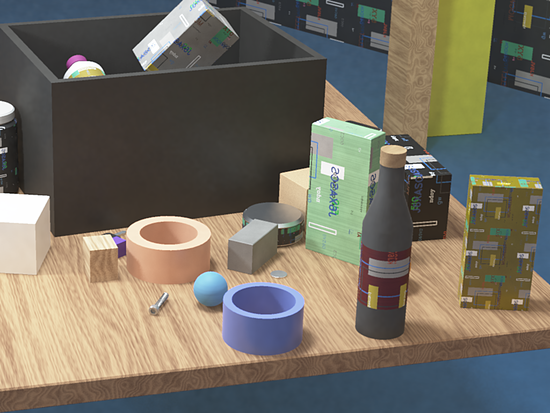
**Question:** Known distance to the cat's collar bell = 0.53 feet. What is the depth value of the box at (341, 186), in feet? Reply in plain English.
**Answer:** Along the camera's viewing axis, the box at (341, 186) is 6 feet out.

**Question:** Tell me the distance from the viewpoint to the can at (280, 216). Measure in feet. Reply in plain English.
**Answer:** Seen from the camera, the can at (280, 216) lies at a depth of 6.3 feet.

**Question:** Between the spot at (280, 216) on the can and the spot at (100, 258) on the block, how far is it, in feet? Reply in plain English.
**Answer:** From the spot at (100, 258) on the block to the spot at (280, 216) on the can it is 0.9 feet.

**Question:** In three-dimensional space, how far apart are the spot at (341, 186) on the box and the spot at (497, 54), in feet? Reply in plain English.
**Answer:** As the crow flies, the spot at (341, 186) on the box to the spot at (497, 54) is 9.6 feet.

